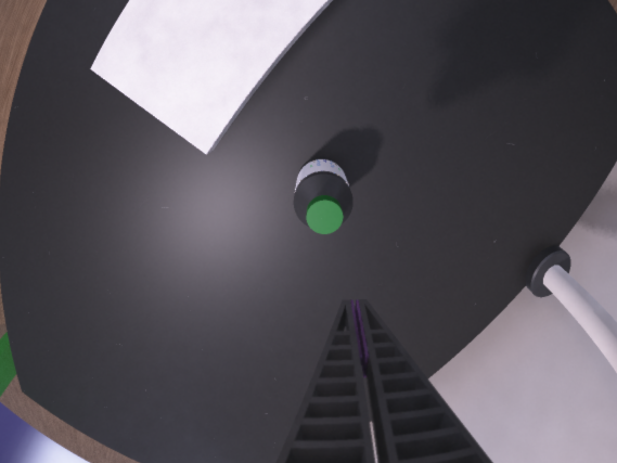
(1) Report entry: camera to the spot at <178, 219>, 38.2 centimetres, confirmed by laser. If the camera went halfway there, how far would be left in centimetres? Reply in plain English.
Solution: That would be 19.1 centimeters.
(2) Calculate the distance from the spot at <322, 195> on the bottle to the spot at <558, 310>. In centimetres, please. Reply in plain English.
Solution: Straight line: 53.2 centimeters.
